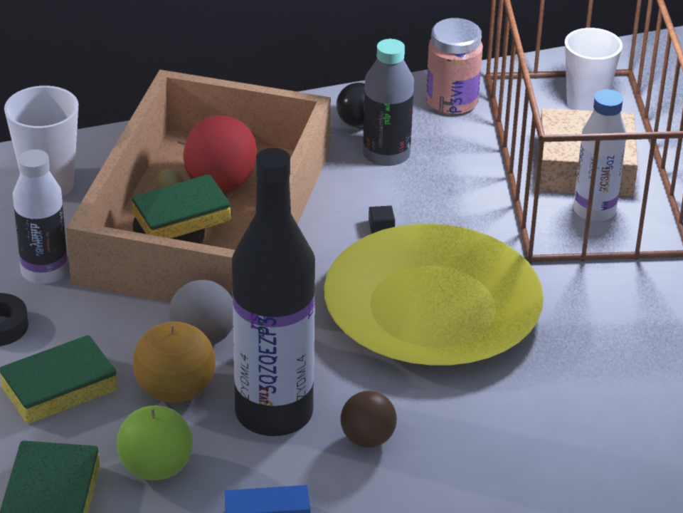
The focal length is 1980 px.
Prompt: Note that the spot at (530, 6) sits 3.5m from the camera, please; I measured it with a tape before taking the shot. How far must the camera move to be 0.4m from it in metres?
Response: 3.1m.

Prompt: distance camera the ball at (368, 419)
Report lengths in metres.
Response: 2.3m.

